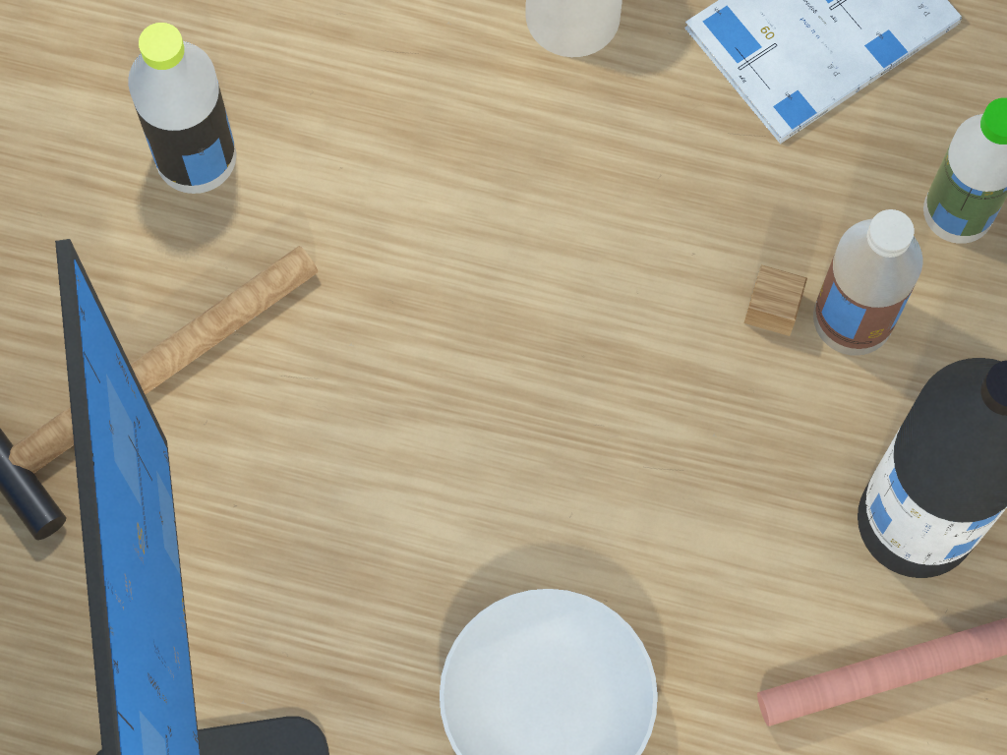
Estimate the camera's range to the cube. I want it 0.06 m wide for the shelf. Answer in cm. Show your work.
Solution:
Actual span ≈ 3.5 cm
Endpoints: (752, 293), (798, 307)
Apparent span = √((798 - 752)² + (307 - 293)²) = 48 px
Focal length ≈ 2210 px
Depth = focal length × actual span / apparent span = 2210 × 3.5 / 48 = 161.1 cm
